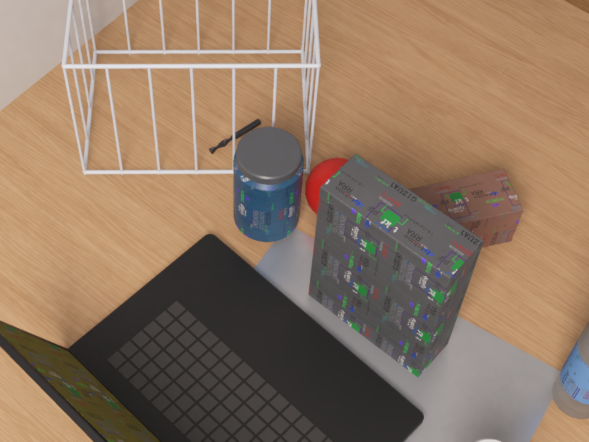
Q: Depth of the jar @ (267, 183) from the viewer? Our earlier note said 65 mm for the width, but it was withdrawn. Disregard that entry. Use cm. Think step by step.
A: Real size ≈ 8.2 cm
Edge pixels: (233, 184), (302, 184)
Size in the image = 302 − 233 = 69 px
Focal length ≈ 1100 px
Depth = focal length × real size / size in the image = 1100 × 8.2 / 69 = 130.7 cm
